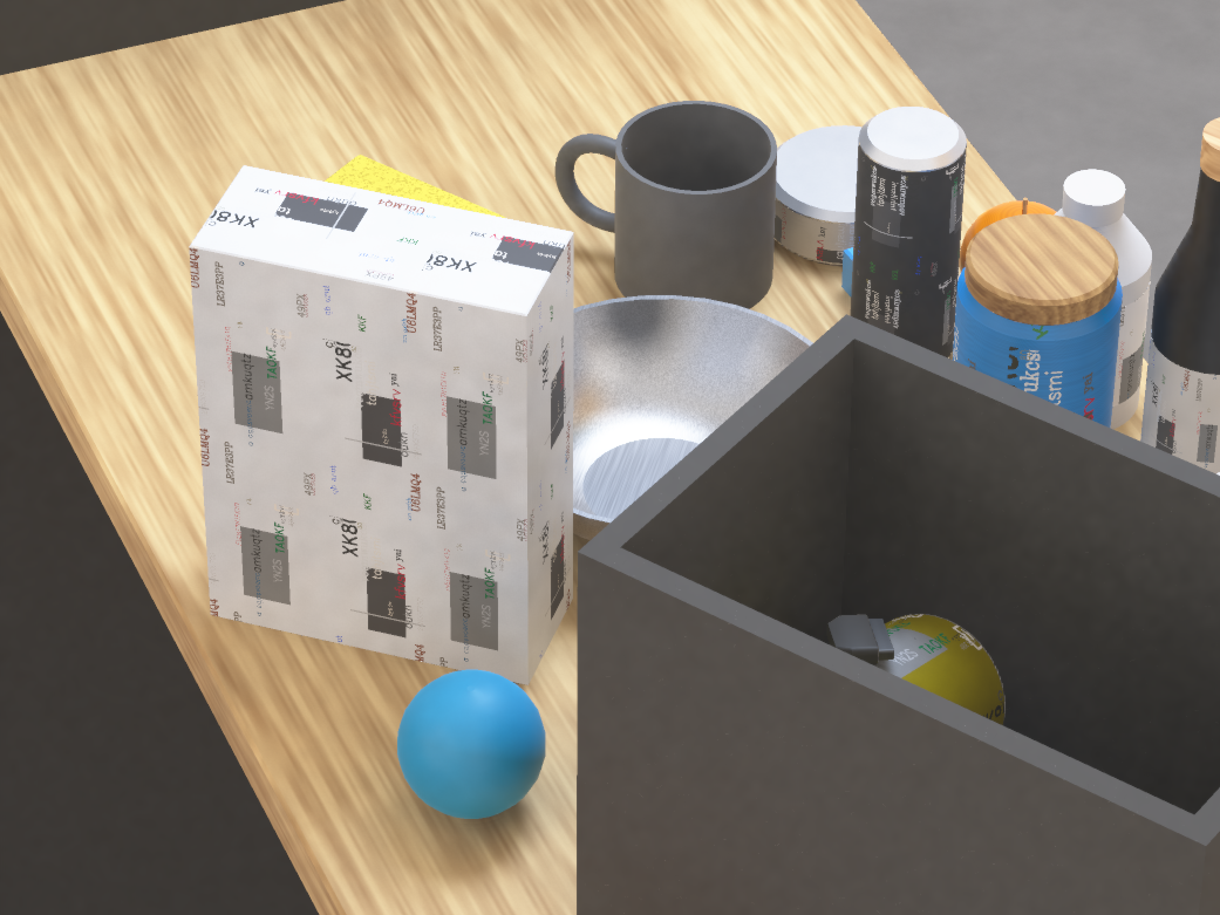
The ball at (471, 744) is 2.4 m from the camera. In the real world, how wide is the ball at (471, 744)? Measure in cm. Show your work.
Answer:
Depth = 240.0 cm (as stated)
Opposite edges: (397, 744), (545, 744)
Size in the image = 545 − 397 = 148 px
Focal length ≈ 4960 px
Actual size = depth × size in the image ÷ focal length = 240.0 × 148 ÷ 4960 = 7.2 cm
